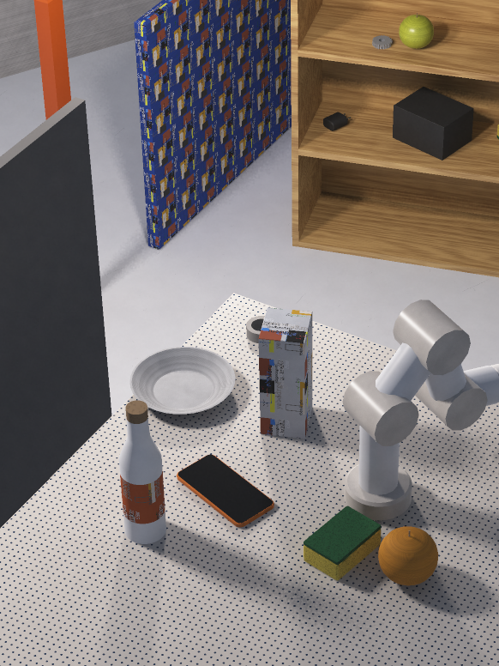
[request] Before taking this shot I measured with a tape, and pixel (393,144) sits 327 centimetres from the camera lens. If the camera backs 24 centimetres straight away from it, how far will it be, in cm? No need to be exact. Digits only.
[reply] 351
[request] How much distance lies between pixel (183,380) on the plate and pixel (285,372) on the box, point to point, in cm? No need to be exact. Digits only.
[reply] 18
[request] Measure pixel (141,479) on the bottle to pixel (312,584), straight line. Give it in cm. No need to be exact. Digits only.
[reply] 20
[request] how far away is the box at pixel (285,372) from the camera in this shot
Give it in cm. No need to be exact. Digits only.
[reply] 208
